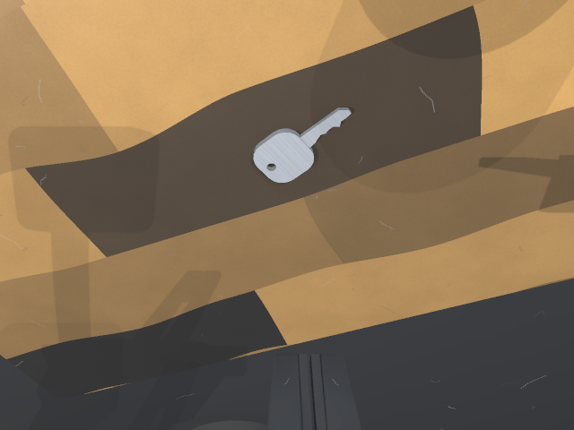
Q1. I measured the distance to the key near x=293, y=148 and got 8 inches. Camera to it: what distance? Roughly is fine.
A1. 8 inches

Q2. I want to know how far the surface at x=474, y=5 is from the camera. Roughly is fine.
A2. 7 inches

